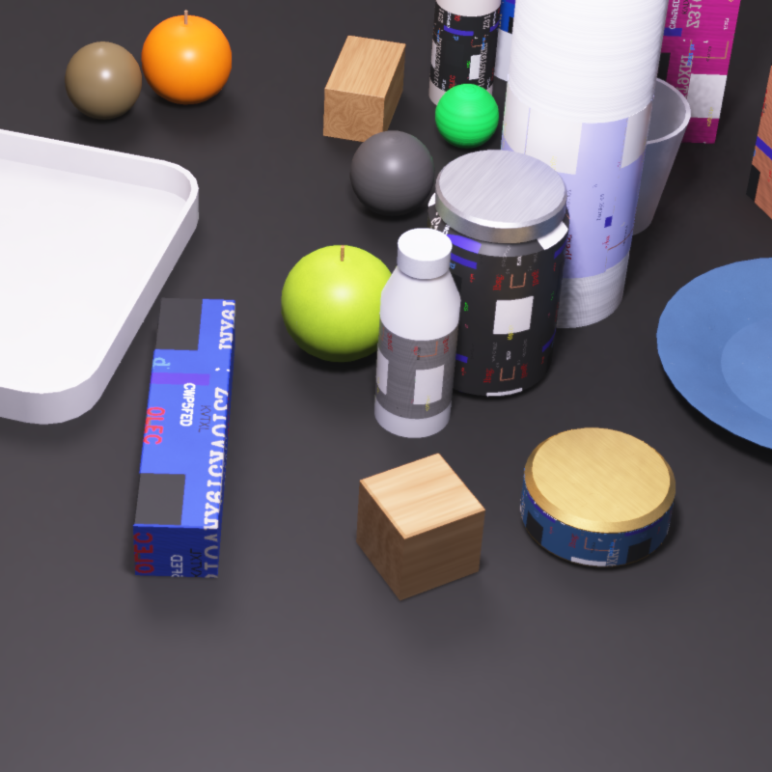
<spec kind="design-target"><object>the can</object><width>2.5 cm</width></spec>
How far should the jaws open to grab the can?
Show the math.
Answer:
Distance ≈ 116.5 cm
Edges: (523, 485), (672, 509)
Apparent size = sqrt((672 - 523)^2 + (509 - 485)^2) = 151 px
Focal length ≈ 2100 px
Real size = distance * apparent size / focal length = 116.5 * 151 / 2100 = 8.4 cm
